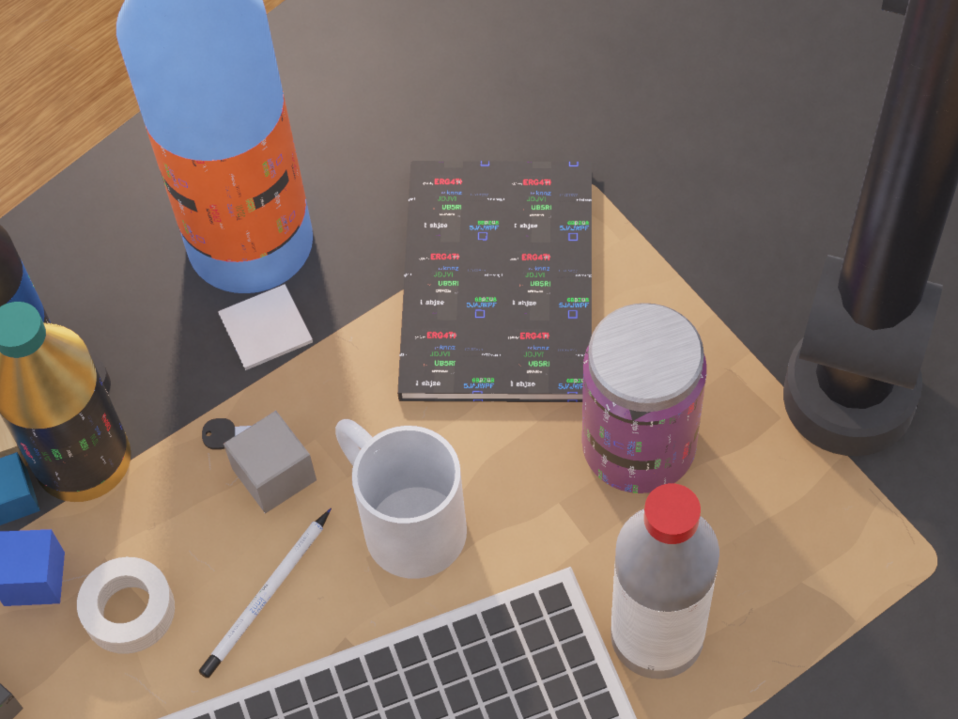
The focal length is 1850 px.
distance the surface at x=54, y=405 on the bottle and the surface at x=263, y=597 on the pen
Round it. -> around 18 centimetres
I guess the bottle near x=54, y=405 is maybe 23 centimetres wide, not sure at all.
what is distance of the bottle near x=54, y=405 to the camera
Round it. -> around 109 centimetres
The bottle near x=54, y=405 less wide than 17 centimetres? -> yes
